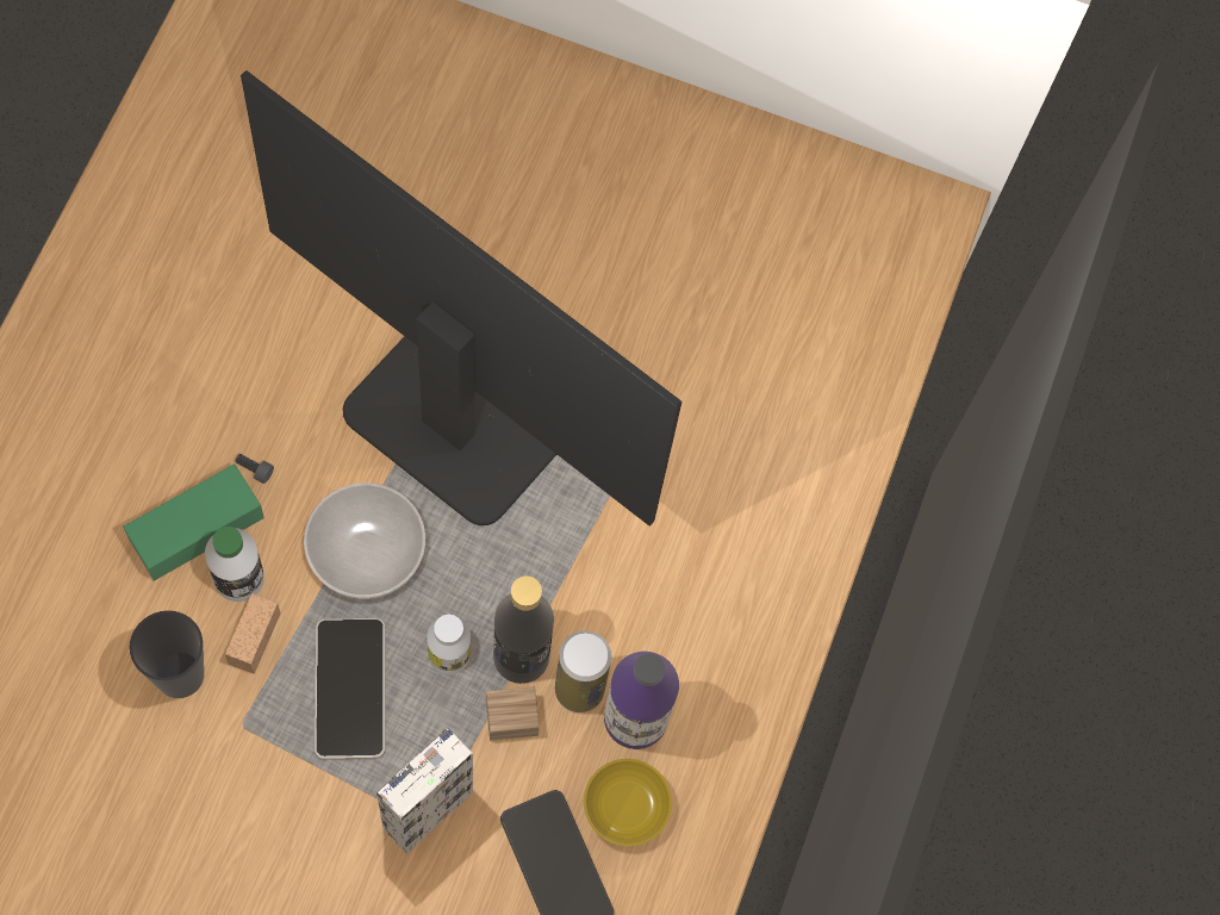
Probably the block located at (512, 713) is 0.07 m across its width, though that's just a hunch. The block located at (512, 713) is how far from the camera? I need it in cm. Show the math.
Real size ≈ 5.2 cm
Edge pixels: (487, 716), (537, 711)
Size in pixels = √((537 - 487)² + (716 - 711)²) = 50 px
Focal length ≈ 2210 px
Distance from the camera = focal length · real size / size in pixels = 2210 · 5.2 / 50 = 229.8 cm
